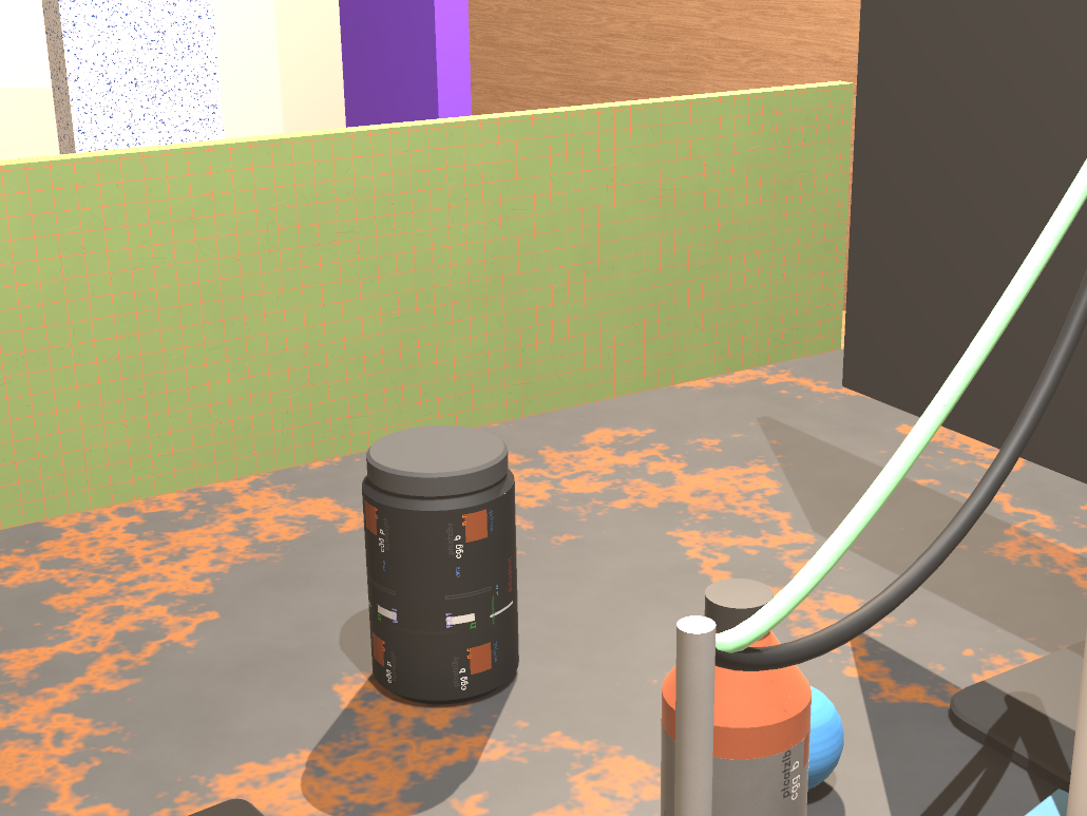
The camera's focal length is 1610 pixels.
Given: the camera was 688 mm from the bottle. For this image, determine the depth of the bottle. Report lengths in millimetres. 688
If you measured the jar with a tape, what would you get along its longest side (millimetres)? 157
